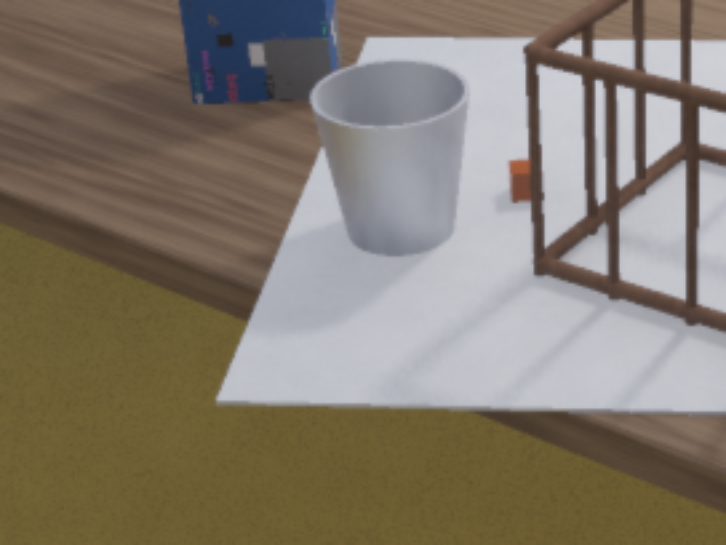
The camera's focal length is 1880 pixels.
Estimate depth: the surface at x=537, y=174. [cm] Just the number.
102.3

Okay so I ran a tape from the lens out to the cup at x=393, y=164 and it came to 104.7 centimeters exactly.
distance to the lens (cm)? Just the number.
104.7

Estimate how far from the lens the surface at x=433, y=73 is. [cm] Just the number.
109.9

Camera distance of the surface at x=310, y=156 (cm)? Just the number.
120.9

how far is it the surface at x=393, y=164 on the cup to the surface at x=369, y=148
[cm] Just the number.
1.6

